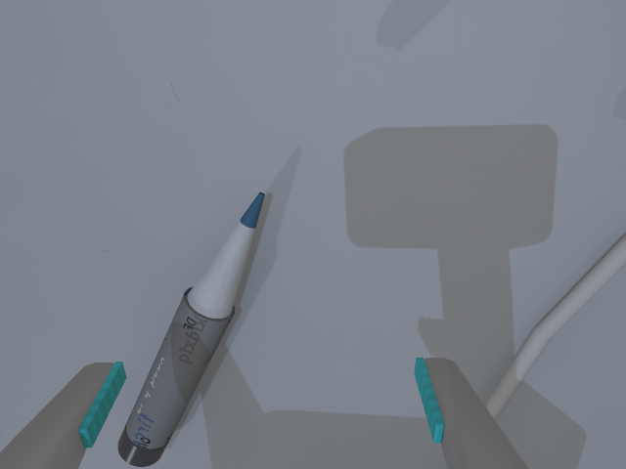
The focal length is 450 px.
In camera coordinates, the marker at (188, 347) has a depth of 13.6 cm.
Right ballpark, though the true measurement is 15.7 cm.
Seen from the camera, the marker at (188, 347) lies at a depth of 15.7 cm.
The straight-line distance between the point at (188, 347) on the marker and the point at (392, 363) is 7.4 cm.
